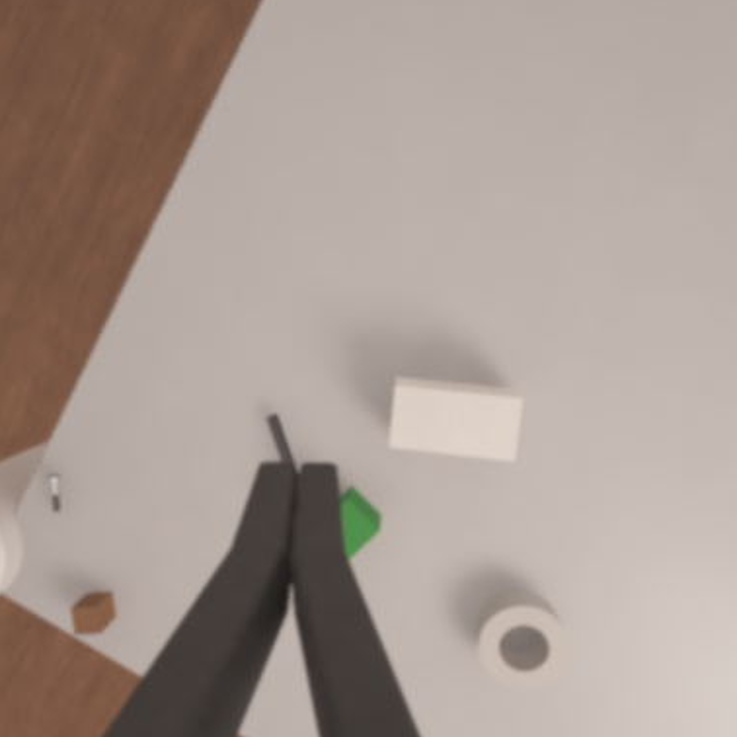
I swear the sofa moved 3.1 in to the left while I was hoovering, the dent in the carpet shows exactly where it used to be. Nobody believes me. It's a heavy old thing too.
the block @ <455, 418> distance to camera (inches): 12.5
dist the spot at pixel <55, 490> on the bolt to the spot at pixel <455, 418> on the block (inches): 11.1
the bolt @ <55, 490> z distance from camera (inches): 14.5
